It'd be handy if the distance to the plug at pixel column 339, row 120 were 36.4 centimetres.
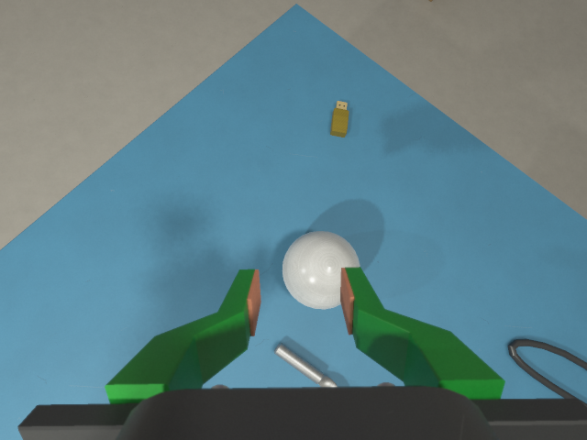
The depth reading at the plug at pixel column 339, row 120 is 32.1 centimetres.
